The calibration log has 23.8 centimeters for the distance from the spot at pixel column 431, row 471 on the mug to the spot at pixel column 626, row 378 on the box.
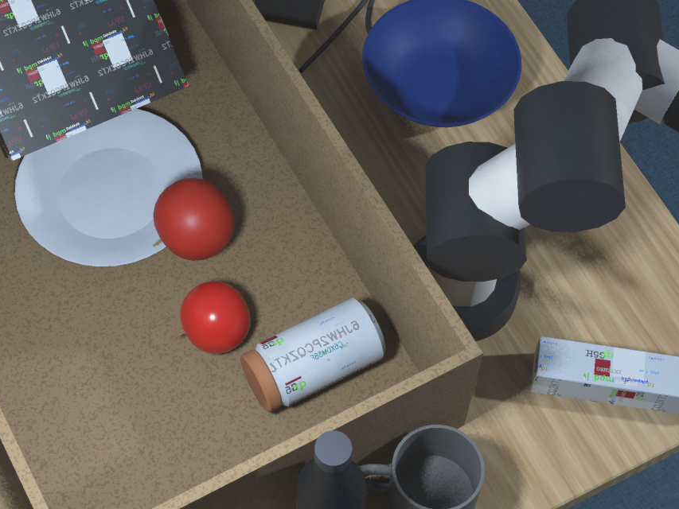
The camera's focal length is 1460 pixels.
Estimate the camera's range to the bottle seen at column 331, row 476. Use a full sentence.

The range from the camera to the bottle seen at column 331, row 476 is 135.3 centimeters.

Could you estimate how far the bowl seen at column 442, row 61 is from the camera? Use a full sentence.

The bowl seen at column 442, row 61 has a depth from the camera of 185.9 centimeters.

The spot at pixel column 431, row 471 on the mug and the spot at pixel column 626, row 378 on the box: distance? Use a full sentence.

The straight-line distance between the spot at pixel column 431, row 471 on the mug and the spot at pixel column 626, row 378 on the box is 23.8 centimeters.

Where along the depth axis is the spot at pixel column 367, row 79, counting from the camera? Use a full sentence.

The z-distance from the camera to the spot at pixel column 367, row 79 is 178.3 centimeters.

